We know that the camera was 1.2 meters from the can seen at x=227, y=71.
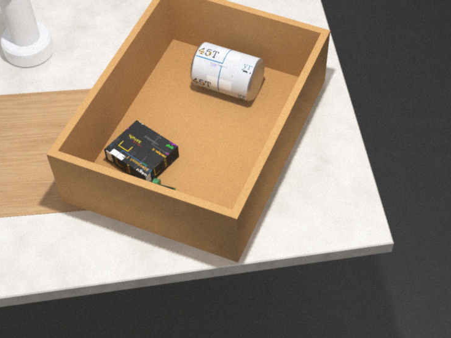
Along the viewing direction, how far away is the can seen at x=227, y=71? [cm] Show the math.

Distance ~ 120.0 cm (given)
There's nothing to calculate: the depth is 120.0 cm.
